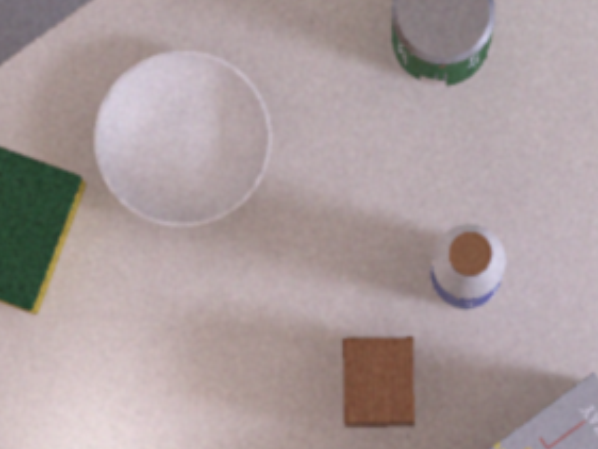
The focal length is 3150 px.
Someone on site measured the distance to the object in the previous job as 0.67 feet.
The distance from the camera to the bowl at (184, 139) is 8 feet.
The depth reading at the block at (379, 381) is 7 feet.
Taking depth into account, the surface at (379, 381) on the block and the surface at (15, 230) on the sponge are 1 foot apart.
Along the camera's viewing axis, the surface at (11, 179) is 8 feet out.
